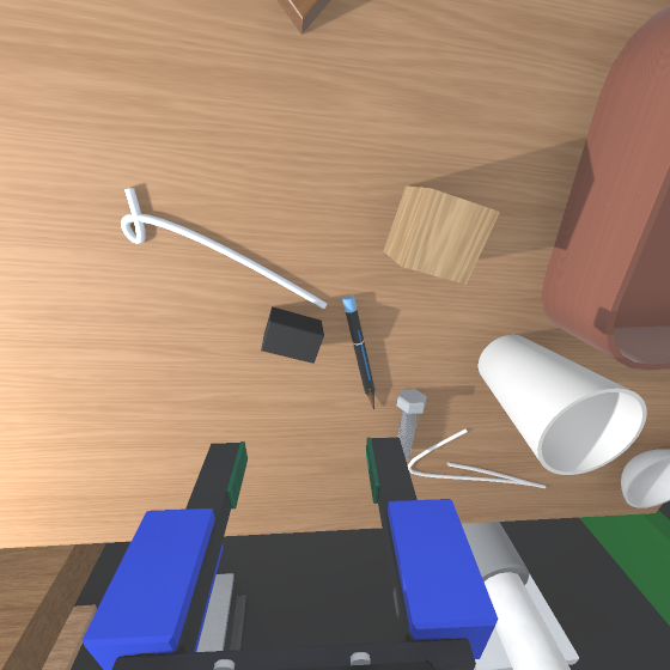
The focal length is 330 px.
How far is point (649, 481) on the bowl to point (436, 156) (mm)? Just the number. 500
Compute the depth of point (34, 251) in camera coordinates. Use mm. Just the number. 233
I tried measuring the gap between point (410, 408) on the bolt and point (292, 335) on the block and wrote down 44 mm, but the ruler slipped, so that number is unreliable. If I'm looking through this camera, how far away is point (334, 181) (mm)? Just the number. 236
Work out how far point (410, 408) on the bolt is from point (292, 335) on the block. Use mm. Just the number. 134
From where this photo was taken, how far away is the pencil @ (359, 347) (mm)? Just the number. 287
